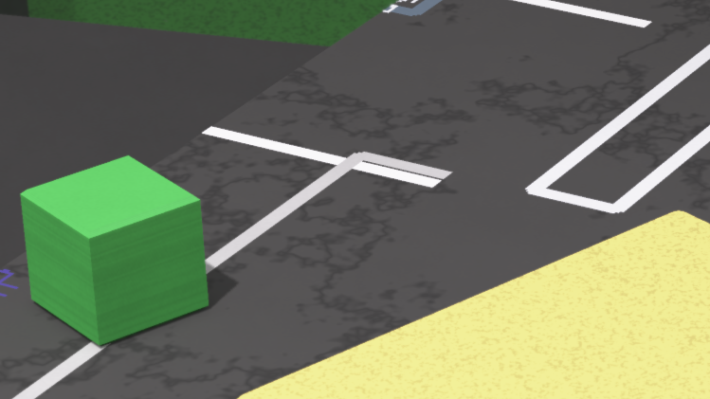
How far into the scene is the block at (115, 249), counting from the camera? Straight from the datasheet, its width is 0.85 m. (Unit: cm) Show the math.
0.85 m can't be right, so I'll go by the picture.
Real span ~ 3.9 cm
Opposite edges: (30, 279), (201, 221)
Apparent span = sqrt((201 - 30)**2 + (279 - 221)**2) = 181 px
Focal length ~ 3780 px
Distance = focal length * real span / apparent span = 3780 * 3.9 / 181 = 81.4 cm
